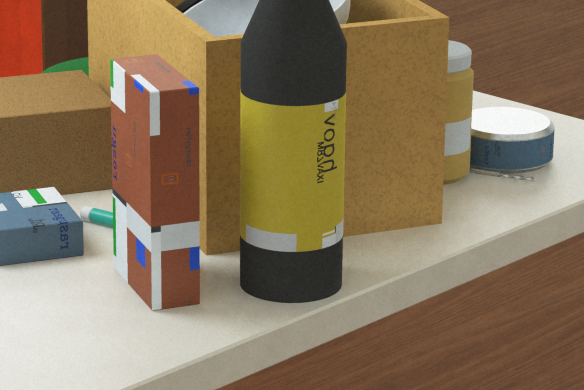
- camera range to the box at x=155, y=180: 5ft
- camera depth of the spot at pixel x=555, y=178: 6ft
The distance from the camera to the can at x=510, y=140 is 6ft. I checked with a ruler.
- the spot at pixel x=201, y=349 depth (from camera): 5ft
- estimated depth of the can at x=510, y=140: 6ft
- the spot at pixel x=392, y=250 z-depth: 5ft
